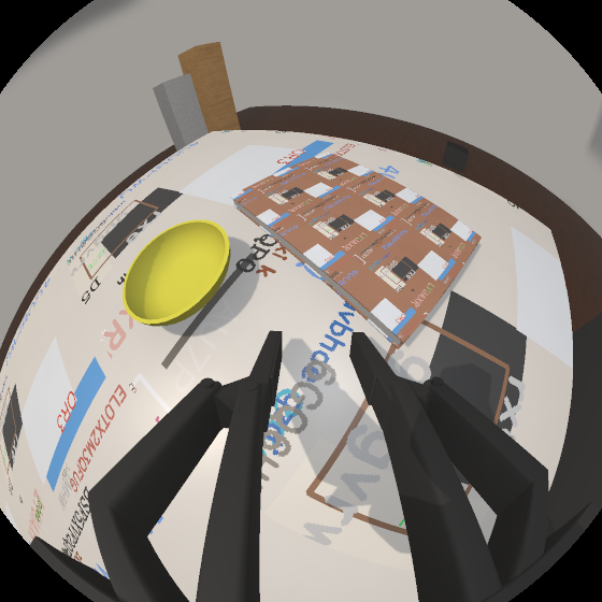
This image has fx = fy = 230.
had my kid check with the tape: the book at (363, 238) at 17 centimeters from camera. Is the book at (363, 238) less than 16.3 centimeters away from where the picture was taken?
no
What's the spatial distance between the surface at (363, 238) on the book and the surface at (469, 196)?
19.9 centimeters
